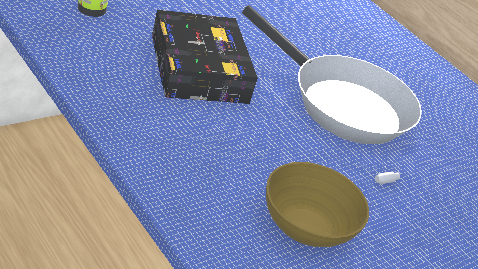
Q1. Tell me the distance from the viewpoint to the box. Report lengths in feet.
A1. 4.4 feet.

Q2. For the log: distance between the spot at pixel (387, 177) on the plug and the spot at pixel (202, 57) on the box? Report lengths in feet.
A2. 1.2 feet.

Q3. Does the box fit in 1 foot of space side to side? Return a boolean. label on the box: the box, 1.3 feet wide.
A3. False

